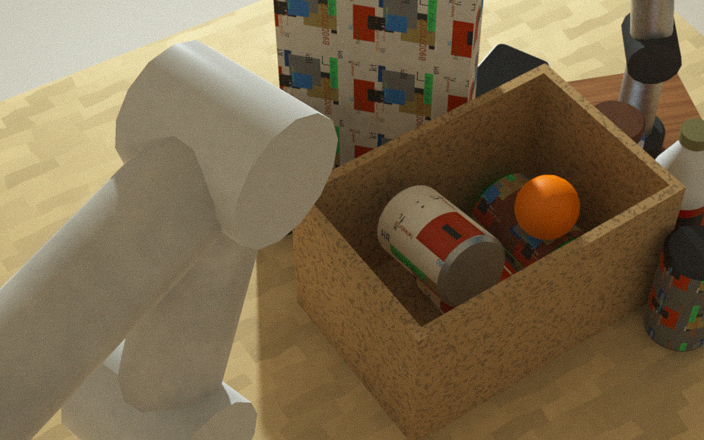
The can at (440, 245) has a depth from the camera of 1145 millimeters.
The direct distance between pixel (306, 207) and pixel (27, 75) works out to 2008 millimeters.
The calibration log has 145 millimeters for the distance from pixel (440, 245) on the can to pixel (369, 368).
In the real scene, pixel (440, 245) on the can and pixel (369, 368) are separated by 145 millimeters, point to point.
